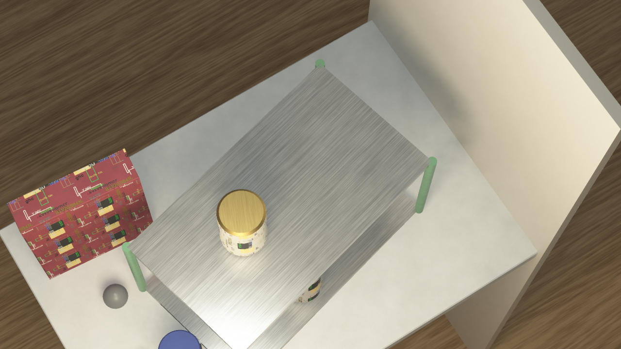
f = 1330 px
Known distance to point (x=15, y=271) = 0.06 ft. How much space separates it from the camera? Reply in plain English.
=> 0.06 ft can't be right. It looks like about 10.4 ft.
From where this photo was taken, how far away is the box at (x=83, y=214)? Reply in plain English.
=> 6.8 ft from the camera.
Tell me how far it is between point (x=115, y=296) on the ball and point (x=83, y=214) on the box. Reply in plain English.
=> It comes to 0.7 ft.
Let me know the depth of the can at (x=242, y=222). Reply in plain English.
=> Close to 6.4 ft.
